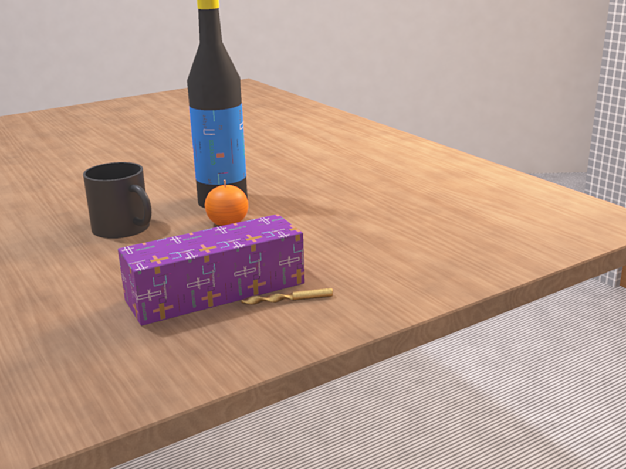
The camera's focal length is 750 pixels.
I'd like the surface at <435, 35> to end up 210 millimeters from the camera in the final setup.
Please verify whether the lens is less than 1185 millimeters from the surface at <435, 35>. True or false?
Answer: False
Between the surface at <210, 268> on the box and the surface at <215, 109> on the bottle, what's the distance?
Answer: Approximately 312 millimeters
